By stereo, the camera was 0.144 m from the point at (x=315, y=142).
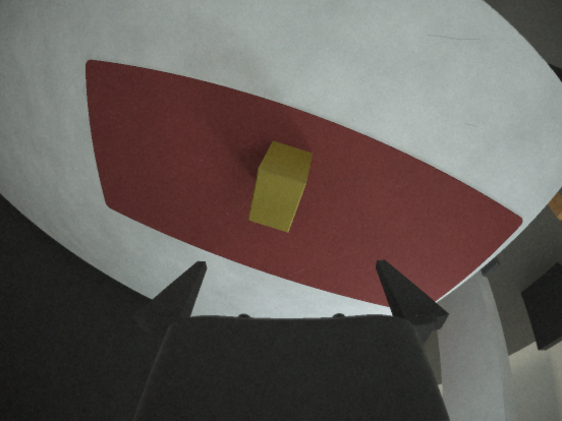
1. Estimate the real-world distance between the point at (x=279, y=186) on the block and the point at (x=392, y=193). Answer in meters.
0.078
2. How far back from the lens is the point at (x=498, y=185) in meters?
0.131
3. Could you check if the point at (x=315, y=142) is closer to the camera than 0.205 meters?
yes
